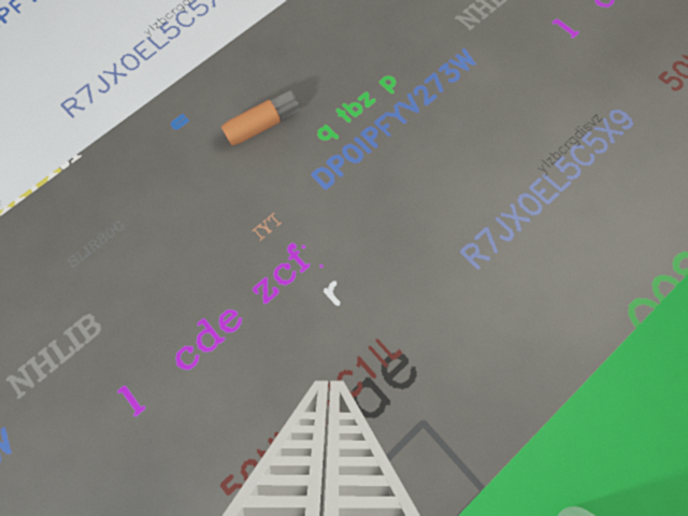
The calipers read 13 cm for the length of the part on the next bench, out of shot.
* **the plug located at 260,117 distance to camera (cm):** 26.3
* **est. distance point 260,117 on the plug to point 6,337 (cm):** 19.5
